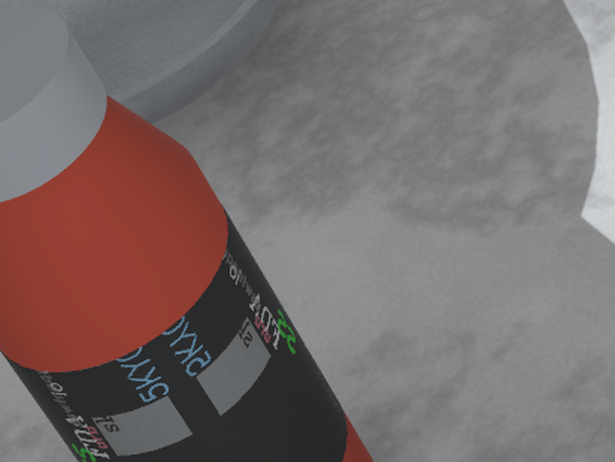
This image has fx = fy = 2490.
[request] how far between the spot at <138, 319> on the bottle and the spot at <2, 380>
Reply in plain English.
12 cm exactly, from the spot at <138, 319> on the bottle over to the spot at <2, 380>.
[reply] Based on your figure, 12 cm.
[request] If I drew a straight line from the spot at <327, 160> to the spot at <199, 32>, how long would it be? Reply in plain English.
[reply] I get 5.9 cm.
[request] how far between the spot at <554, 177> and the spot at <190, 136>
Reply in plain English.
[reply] It comes to 9 cm.
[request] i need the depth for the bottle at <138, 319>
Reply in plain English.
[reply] 36.9 cm from the camera.
